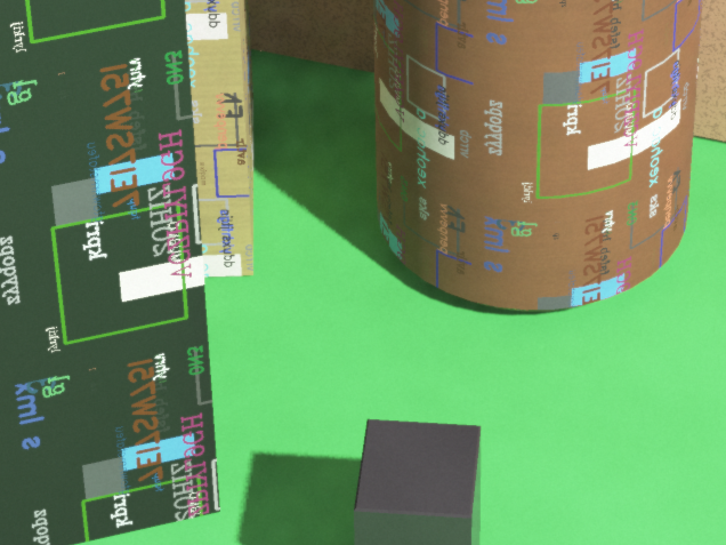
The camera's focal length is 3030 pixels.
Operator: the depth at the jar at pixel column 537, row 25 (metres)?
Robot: 0.646
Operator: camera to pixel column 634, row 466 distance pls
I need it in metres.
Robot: 0.67
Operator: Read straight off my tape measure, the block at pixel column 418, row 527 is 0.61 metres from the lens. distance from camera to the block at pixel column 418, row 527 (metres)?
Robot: 0.61
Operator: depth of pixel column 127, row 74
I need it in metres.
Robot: 0.574
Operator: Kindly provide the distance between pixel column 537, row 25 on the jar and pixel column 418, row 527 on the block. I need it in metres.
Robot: 0.112
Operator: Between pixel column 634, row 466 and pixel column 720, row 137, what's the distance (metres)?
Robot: 0.115
